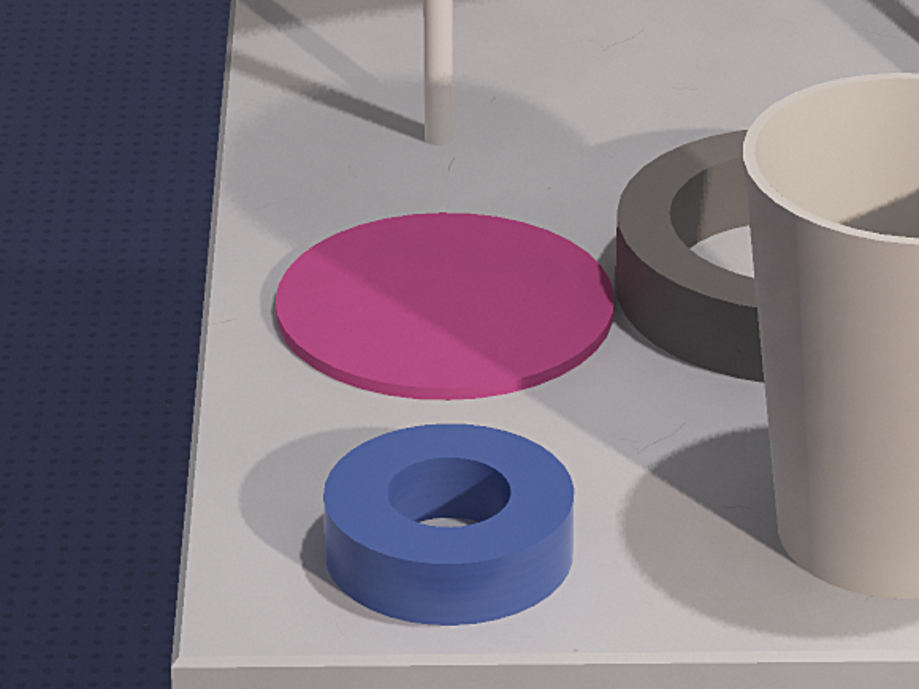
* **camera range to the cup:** 95cm.
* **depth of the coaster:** 111.8cm.
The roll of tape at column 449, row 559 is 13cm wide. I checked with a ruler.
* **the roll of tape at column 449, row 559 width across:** 13cm.
